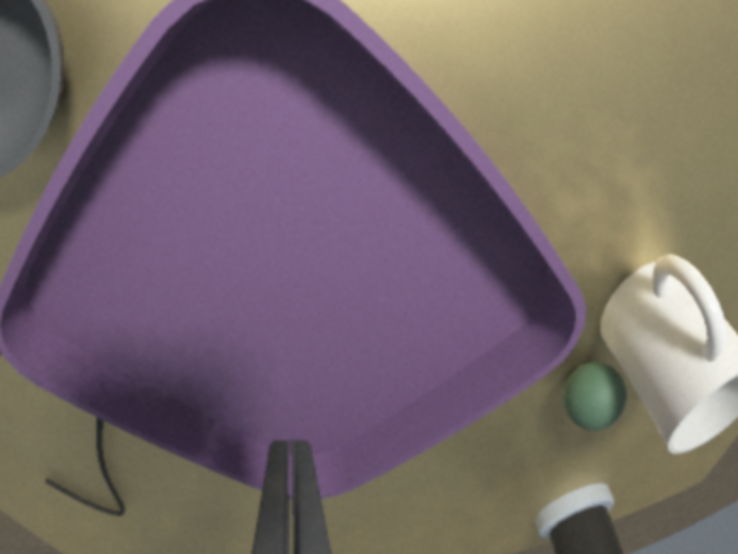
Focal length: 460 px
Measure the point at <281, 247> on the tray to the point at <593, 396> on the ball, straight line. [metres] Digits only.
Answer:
0.198
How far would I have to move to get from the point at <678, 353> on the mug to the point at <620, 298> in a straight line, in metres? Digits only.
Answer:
0.052
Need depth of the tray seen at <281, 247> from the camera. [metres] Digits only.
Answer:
0.188
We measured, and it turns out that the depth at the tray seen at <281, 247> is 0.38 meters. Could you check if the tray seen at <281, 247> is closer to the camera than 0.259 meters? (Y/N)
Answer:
N
